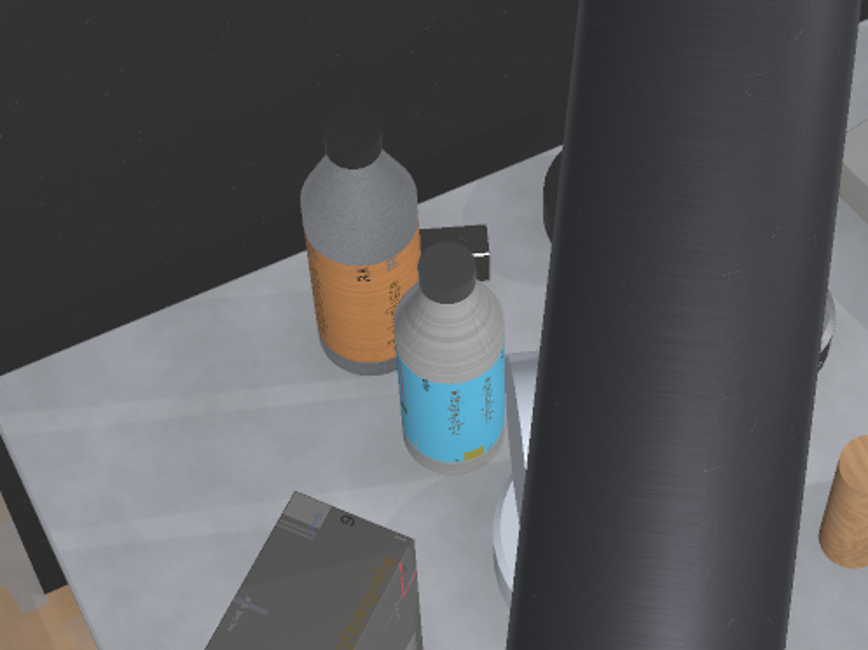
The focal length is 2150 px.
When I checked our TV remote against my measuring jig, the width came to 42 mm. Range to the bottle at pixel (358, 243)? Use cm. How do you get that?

Actual size ≈ 6.2 cm
Opposite edges: (305, 246), (419, 237)
Apparent size = √((419 − 305)² + (246 − 237)²) = 114 px
Distance from the camera = focal length × actual size / apparent size = 2150 × 6.2 / 114 = 116.9 cm
